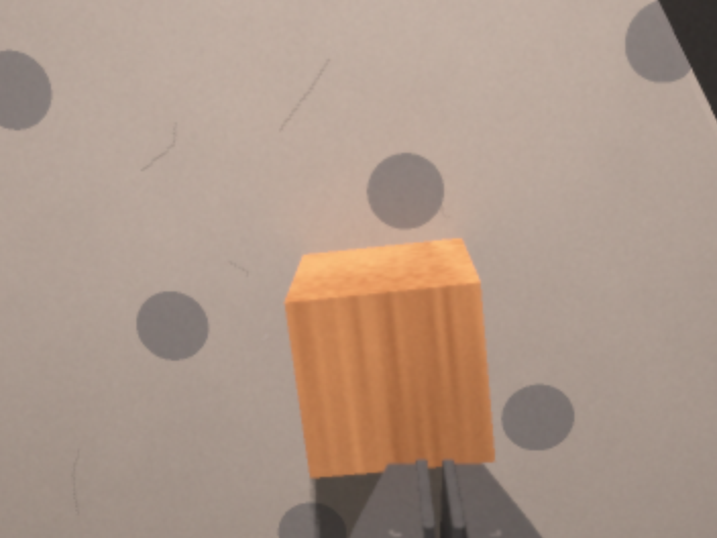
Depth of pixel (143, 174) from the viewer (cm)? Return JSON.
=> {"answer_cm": 15.8}
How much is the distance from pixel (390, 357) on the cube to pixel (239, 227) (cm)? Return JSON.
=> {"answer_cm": 4.6}
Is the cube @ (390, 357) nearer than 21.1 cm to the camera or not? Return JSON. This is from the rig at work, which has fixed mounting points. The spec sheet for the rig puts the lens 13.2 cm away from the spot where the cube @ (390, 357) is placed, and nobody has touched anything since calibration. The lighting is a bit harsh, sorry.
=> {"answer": true}
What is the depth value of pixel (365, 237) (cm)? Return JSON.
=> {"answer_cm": 16}
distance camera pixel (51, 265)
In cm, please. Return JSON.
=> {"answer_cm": 16.3}
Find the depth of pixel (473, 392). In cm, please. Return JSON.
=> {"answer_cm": 13.3}
